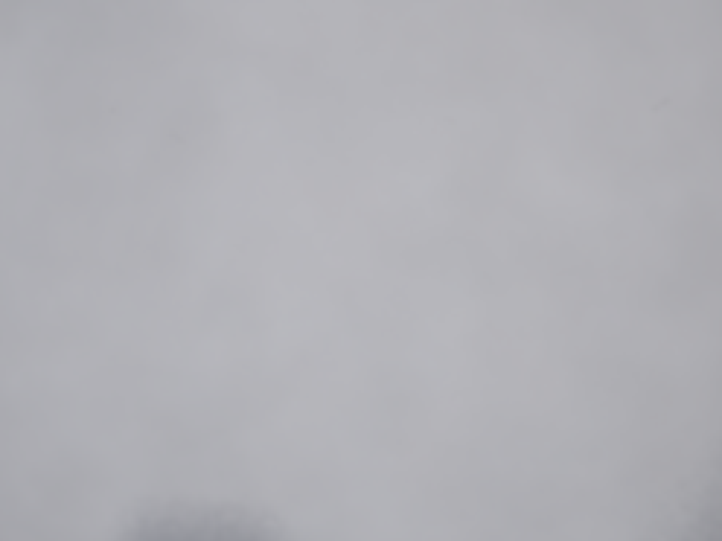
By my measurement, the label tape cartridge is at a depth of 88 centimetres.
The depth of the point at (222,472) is 17 centimetres.
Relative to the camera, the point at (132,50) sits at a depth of 16 centimetres.
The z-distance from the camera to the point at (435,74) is 16 centimetres.
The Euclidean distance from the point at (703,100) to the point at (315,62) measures 10 centimetres.
